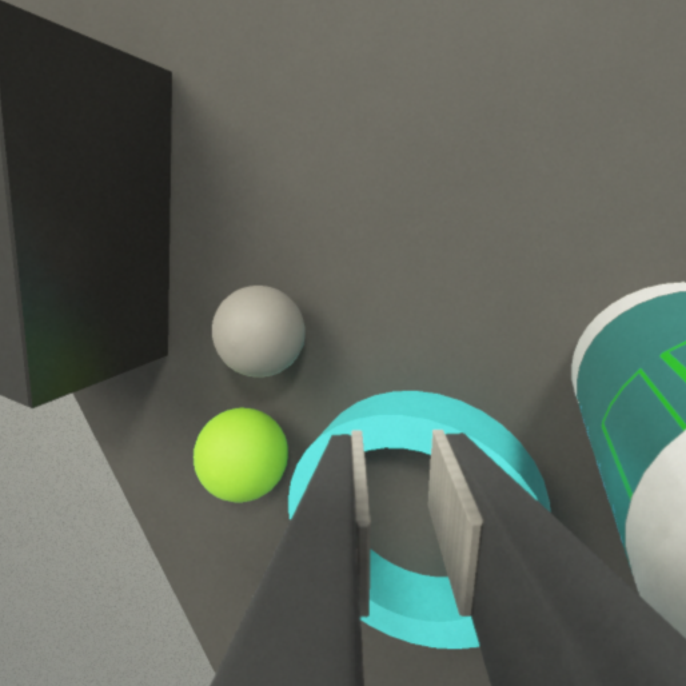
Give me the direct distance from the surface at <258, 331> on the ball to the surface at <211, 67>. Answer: Approximately 0.105m.
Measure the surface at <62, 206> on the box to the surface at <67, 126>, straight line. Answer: Straight line: 0.025m.
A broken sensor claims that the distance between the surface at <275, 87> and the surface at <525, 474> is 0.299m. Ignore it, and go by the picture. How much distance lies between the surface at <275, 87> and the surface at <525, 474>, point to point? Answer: It's about 0.164m.
